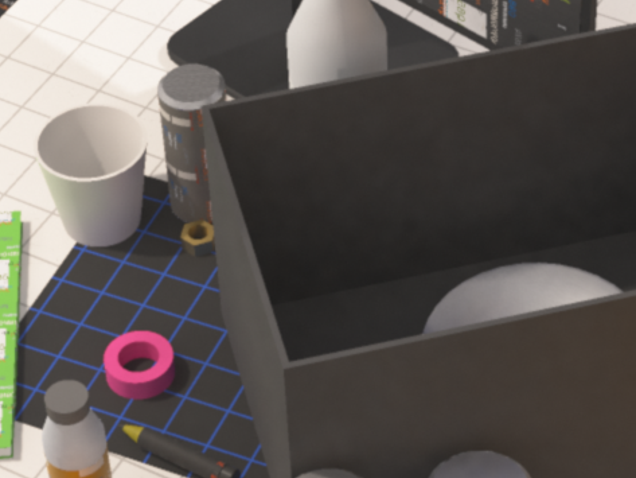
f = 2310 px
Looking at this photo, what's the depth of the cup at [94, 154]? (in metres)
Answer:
The cup at [94, 154] sits 1.89 m from the camera.
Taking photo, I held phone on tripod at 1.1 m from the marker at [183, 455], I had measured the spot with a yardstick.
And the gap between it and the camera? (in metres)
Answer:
In camera coordinates, the marker at [183, 455] has a depth of 1.1 m.
